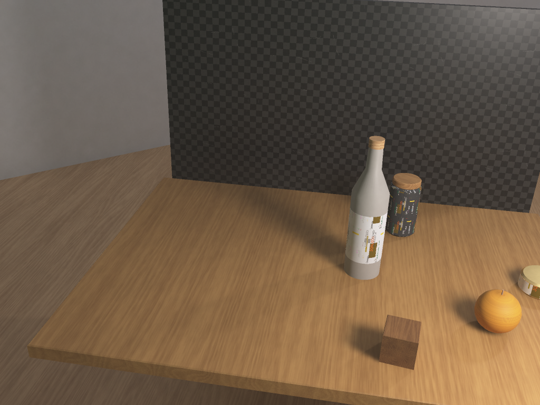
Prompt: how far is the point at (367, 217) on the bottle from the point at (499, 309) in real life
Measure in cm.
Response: roughly 29.3 centimetres

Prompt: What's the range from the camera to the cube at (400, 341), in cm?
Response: roughly 95.2 centimetres

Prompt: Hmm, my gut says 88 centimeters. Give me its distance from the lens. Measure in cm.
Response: roughly 95.2 centimetres

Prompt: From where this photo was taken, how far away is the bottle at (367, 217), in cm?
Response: roughly 113.6 centimetres

